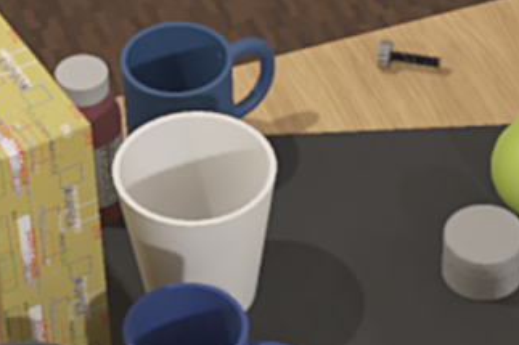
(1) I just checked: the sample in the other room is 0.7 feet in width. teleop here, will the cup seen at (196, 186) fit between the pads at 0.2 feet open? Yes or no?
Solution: no
